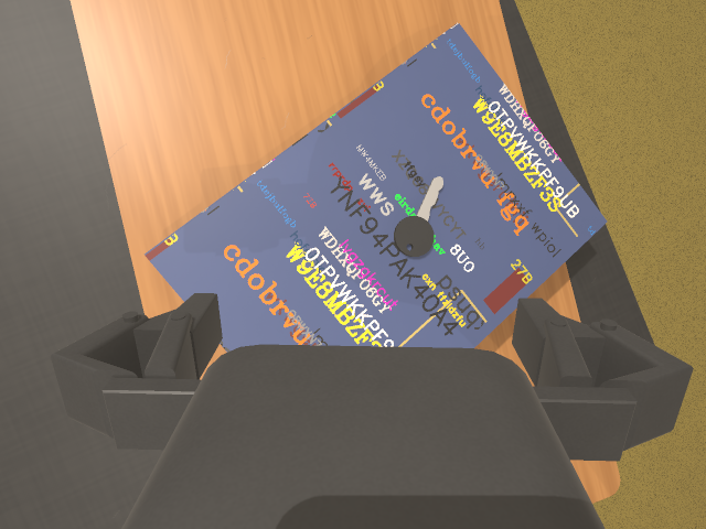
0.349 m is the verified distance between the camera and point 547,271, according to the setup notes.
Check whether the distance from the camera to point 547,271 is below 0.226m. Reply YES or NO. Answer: NO.
